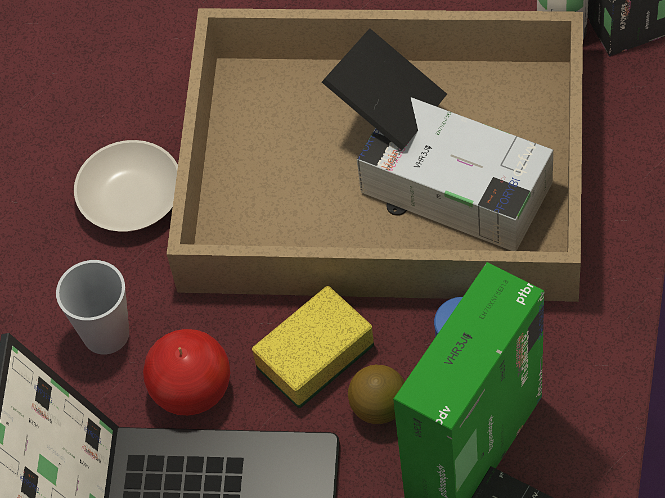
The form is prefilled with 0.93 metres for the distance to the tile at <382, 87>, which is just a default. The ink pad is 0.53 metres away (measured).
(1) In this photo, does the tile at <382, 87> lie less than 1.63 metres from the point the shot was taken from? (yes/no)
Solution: No
